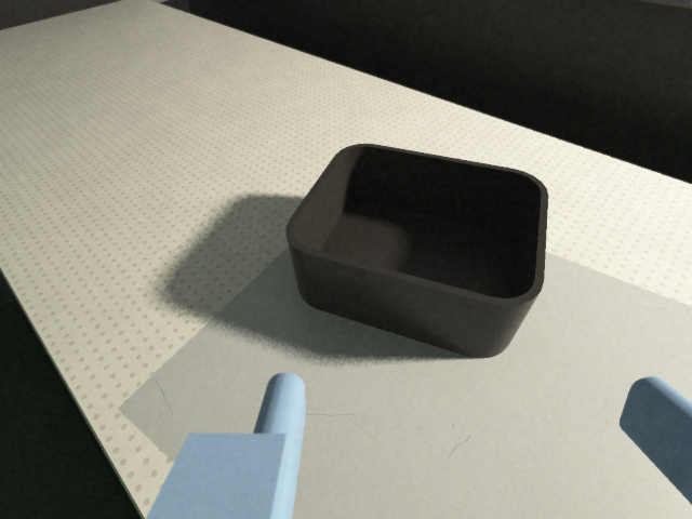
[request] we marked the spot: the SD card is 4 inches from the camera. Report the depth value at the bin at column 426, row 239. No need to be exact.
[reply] Approx. 17 inches
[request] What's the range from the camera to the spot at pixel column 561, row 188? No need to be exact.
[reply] Approx. 19 inches
